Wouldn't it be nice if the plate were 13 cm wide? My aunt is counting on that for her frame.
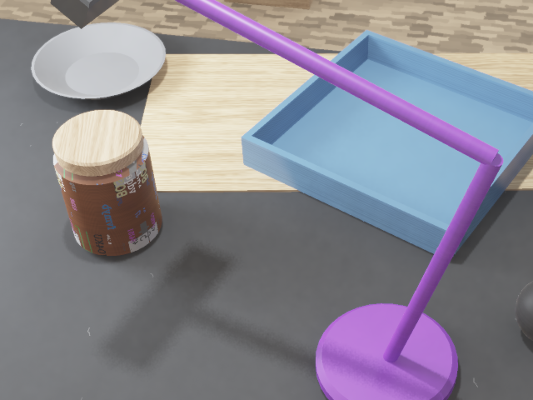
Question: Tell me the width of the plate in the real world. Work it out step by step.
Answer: Depth ≈ 98.9 cm
Edges: (32, 60), (164, 60)
Apparent span = 164 - 32 = 132 px
Focal length ≈ 890 px
Actual span = depth × apparent span / focal length = 98.9 × 132 / 890 = 14.7 cm
